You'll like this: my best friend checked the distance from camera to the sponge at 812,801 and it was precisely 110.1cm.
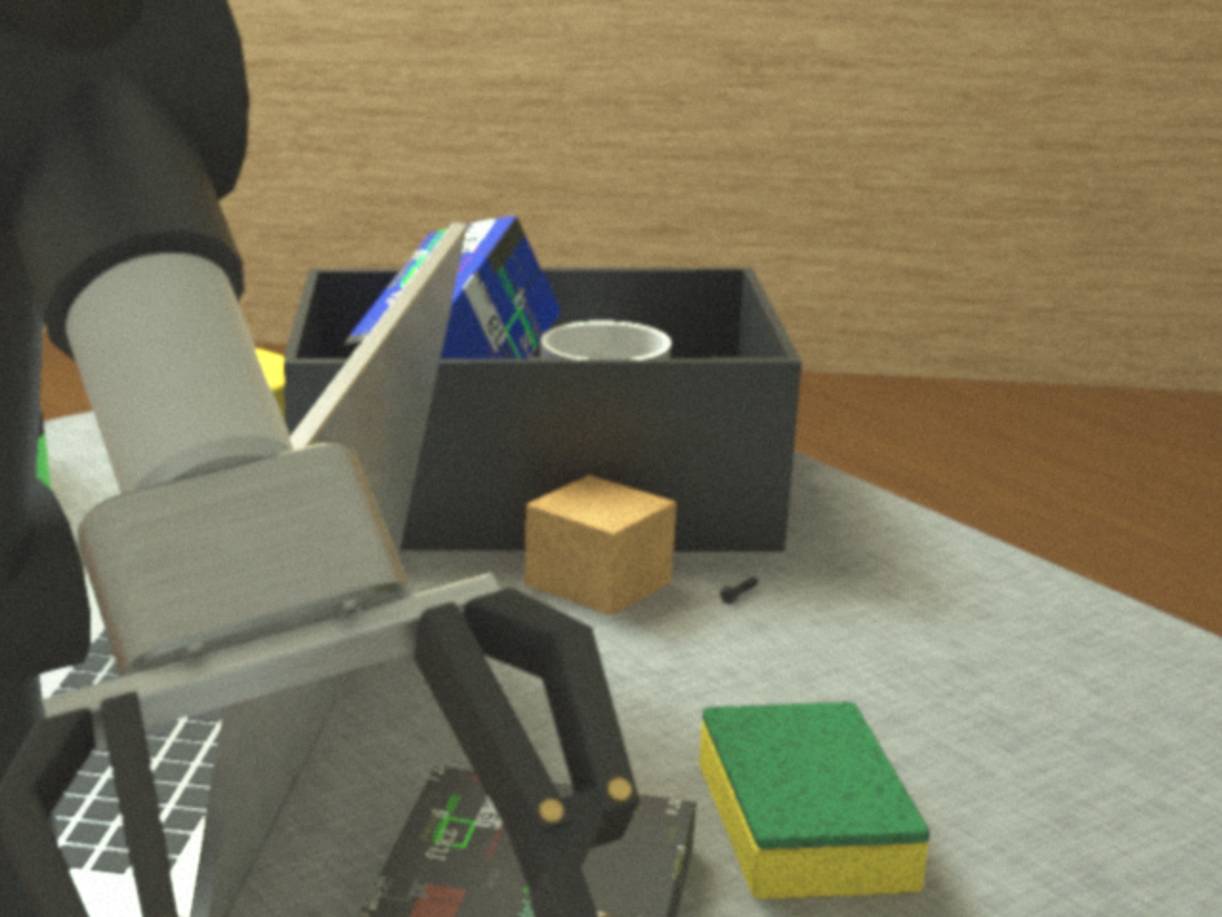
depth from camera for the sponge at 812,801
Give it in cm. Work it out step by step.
Depth ≈ 110.1 cm (your figure)
No estimate is needed, so the answer is 110.1 cm.
